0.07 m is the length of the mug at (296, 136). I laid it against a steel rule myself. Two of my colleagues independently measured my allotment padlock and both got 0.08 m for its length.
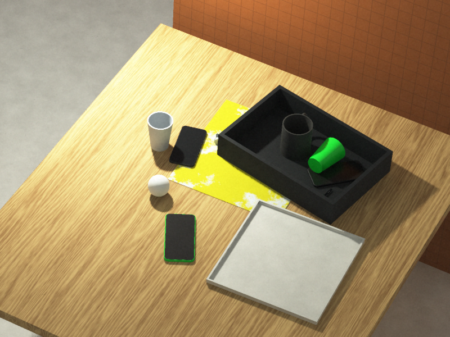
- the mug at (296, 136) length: 0.07 m
